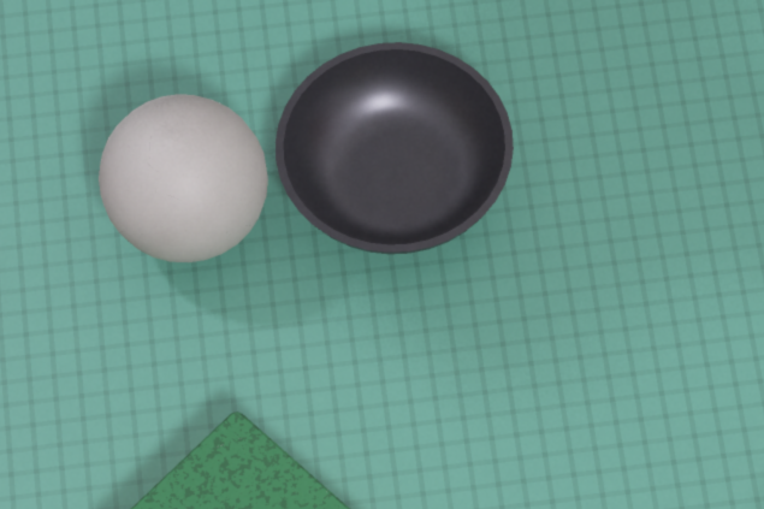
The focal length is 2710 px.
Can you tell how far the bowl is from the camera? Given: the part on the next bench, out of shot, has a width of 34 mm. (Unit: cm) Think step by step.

Actual span ~ 8.7 cm
Opposite edges: (276, 148), (513, 148)
Span in the image = 513 - 276 = 237 px
Depth = focal length * actual span / span in the image = 2710 * 8.7 / 237 = 99.5 cm
